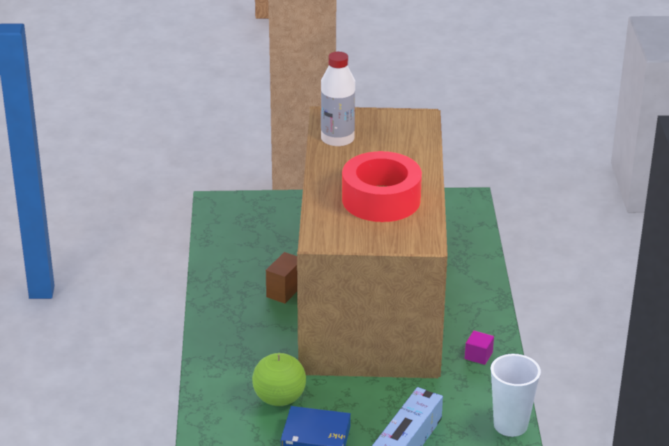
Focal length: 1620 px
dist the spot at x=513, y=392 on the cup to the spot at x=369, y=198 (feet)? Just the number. 1.1
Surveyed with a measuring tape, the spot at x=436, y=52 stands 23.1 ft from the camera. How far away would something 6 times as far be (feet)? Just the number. 138.6
